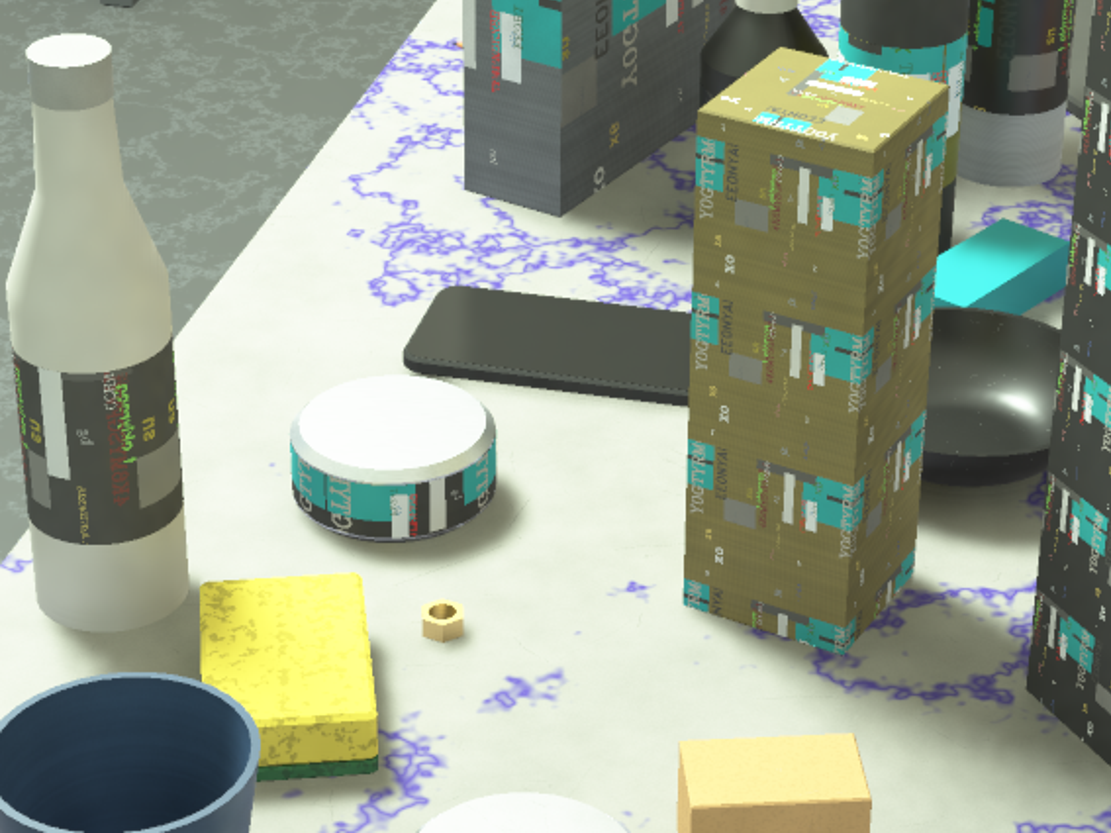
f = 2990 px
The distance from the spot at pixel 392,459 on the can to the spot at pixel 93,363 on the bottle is 15.2 centimeters.
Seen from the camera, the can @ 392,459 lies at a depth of 120.6 centimeters.
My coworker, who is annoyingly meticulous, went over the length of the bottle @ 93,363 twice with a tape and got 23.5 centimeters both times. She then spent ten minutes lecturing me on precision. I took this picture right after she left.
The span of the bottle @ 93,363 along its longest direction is 23.5 centimeters.
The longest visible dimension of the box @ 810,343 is 22.5 centimeters.
